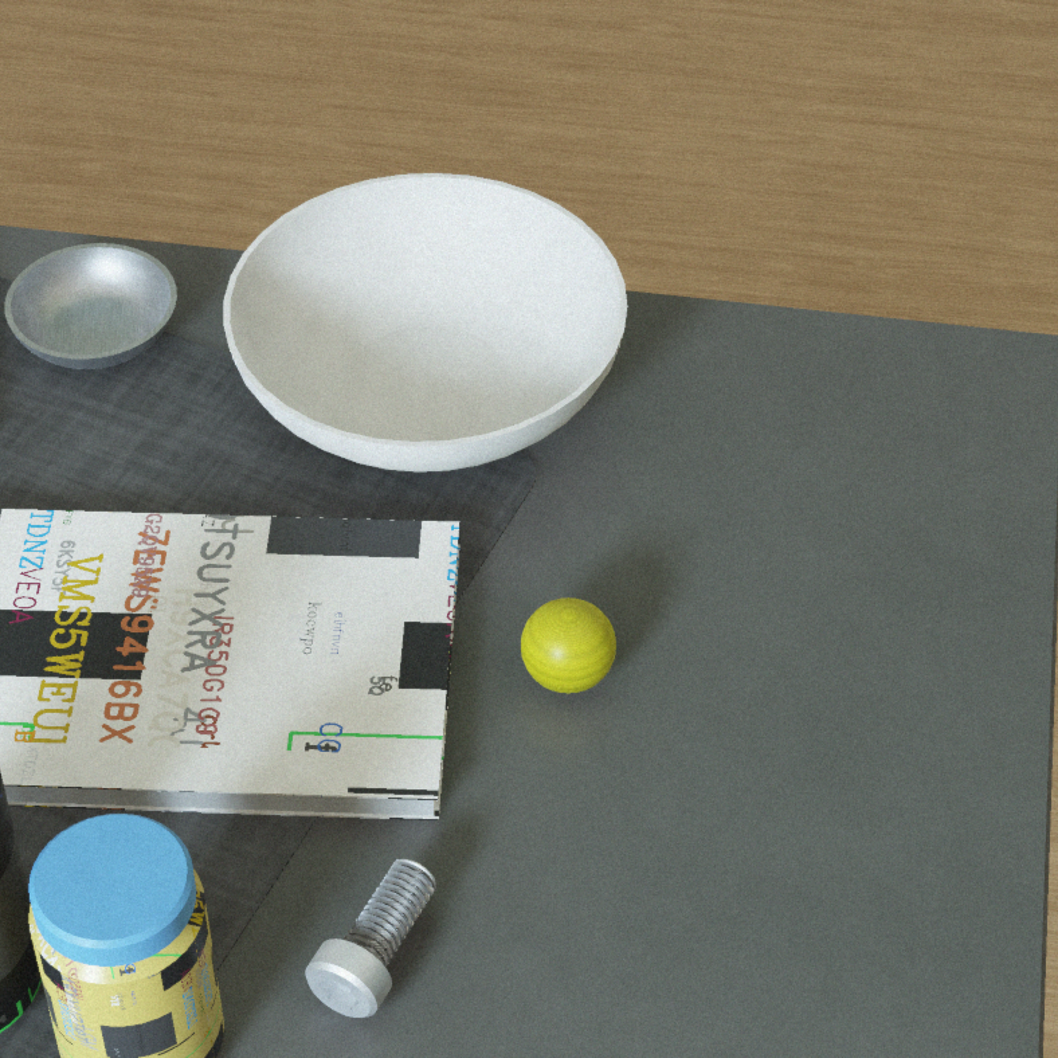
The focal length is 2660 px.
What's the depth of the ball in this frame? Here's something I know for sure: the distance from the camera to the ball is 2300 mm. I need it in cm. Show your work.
Depth = 230.0 cm (given)
There's nothing to calculate: the depth is 230.0 cm.
